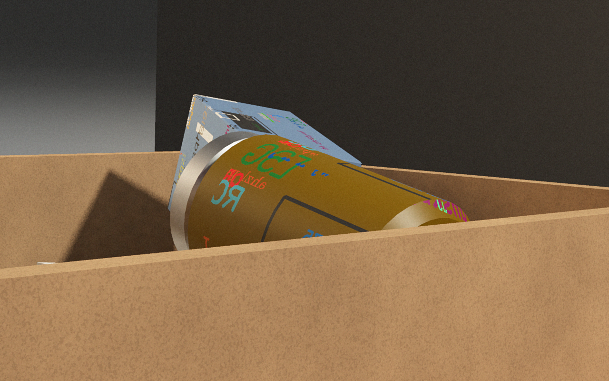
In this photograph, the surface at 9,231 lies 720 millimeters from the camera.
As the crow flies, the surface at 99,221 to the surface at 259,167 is 277 millimeters.
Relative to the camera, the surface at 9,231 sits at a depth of 720 millimeters.
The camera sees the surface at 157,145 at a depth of 5786 millimeters.
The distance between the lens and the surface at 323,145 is 658 millimeters.
